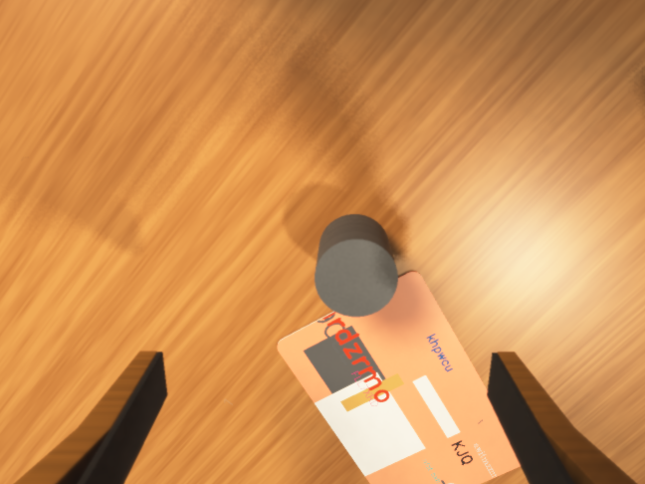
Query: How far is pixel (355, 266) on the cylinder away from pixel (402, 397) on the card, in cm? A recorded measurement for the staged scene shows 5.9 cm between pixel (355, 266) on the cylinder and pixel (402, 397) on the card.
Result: 5.9 cm
